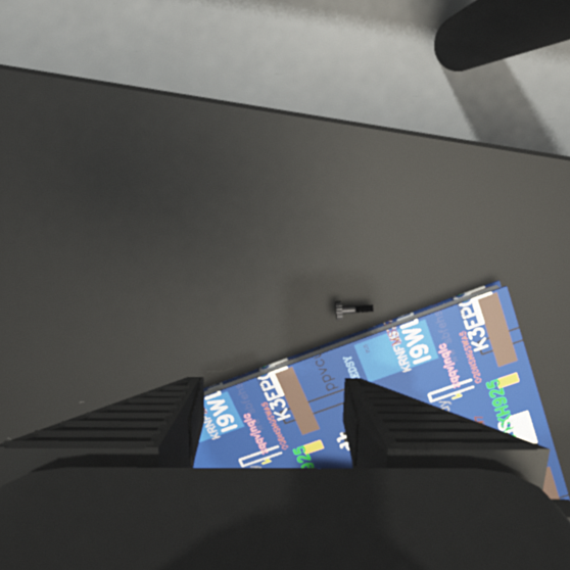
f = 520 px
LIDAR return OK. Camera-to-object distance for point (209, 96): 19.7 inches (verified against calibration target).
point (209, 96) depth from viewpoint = 19.7 inches
